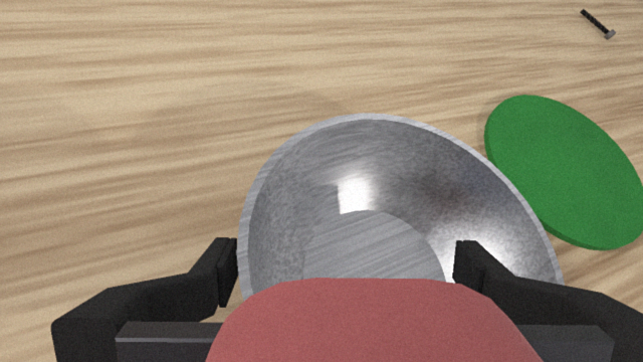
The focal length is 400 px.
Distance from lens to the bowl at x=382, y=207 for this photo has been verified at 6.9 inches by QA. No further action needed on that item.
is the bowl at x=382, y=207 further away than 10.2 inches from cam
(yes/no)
No
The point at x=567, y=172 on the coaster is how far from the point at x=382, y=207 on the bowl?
I get 4.8 inches.
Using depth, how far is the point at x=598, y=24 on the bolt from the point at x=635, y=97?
It comes to 2.9 inches.
